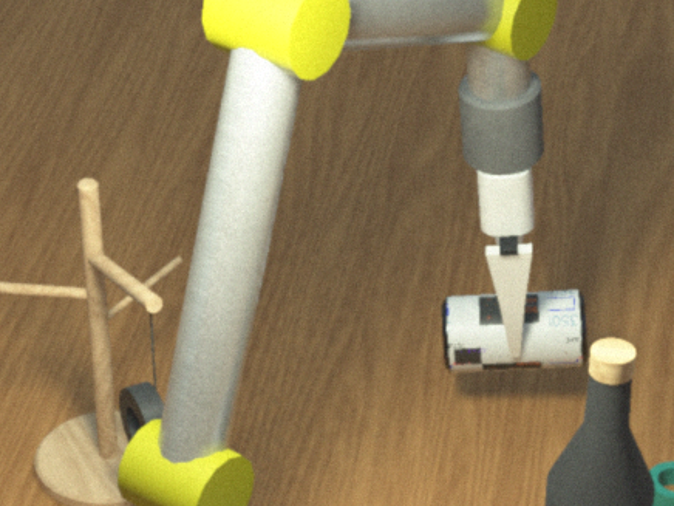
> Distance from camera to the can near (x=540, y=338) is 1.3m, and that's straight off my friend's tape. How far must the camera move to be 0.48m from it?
0.82m
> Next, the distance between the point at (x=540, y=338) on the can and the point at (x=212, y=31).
0.39m
